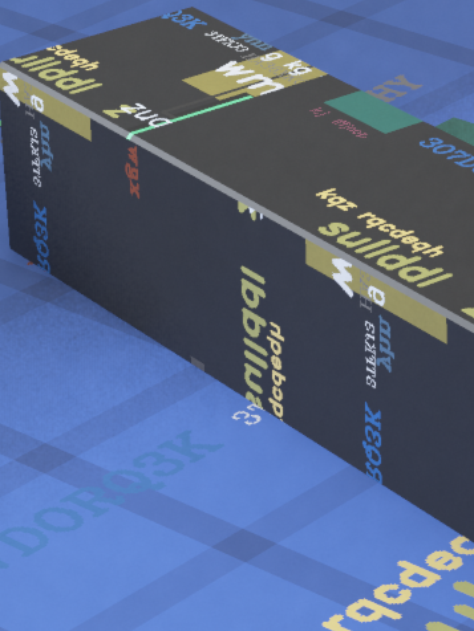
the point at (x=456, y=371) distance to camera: 49.6 cm.
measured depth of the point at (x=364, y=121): 55.9 cm.
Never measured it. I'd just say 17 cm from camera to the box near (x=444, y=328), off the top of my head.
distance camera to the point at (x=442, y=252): 51.2 cm.
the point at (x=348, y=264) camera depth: 51.2 cm.
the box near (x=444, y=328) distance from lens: 49.5 cm.
